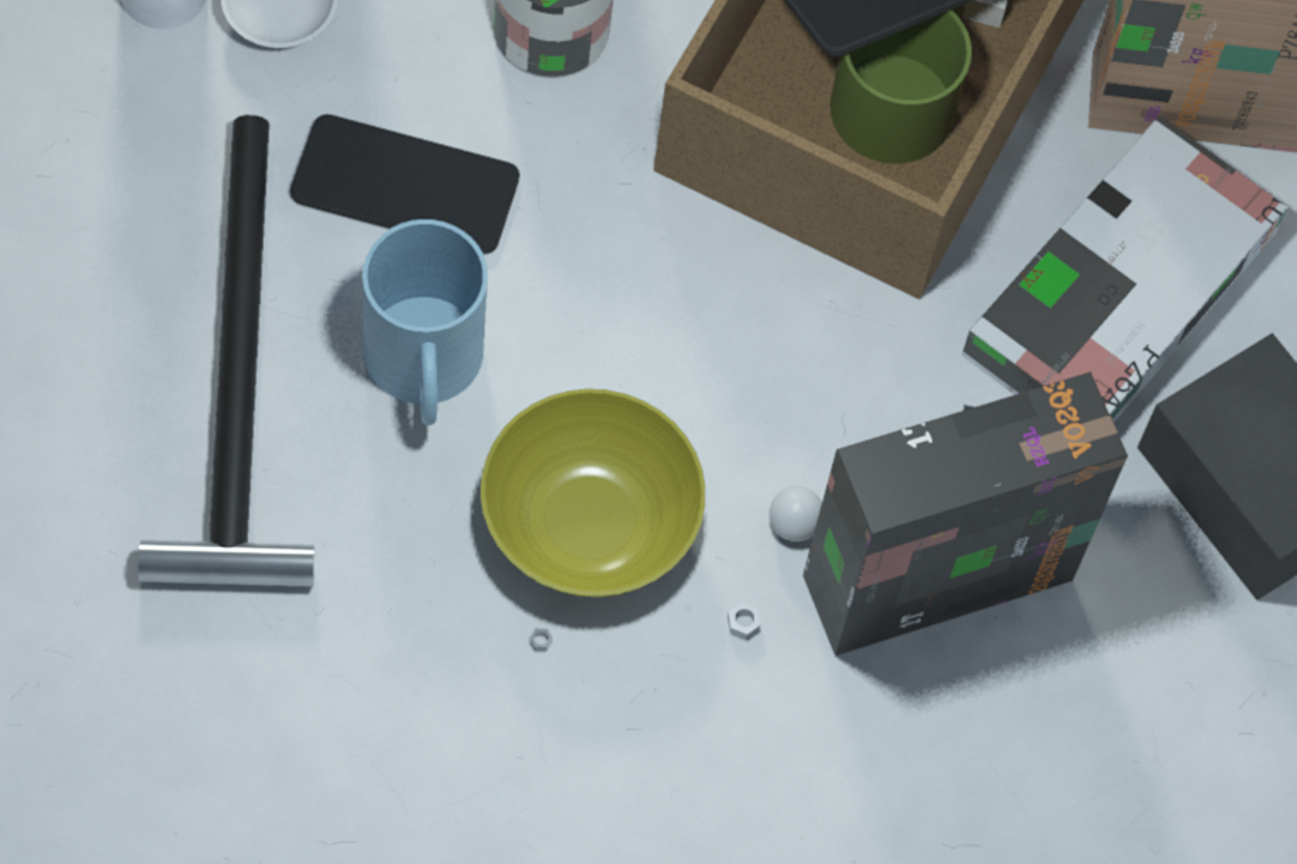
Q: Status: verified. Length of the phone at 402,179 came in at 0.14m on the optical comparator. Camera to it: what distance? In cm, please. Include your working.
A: Actual span = 14.0 cm, as given
Edge pixels: (302, 156), (507, 211)
Span in the image = sqrt((507 - 302)**2 + (211 - 156)**2) = 212 px
Focal length ~ 3750 px
Distance from the camera = focal length * actual span / span in the image = 3750 * 14.0 / 212 = 247.6 cm
